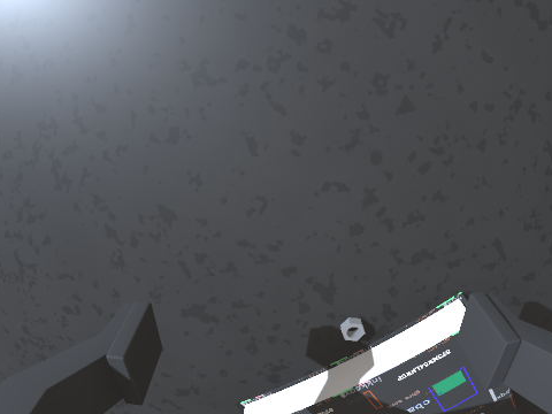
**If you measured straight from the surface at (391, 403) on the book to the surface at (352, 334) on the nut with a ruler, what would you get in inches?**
1.5

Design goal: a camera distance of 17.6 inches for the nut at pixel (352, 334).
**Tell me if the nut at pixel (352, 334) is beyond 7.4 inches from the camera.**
no

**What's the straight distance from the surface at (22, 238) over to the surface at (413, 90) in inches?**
7.8

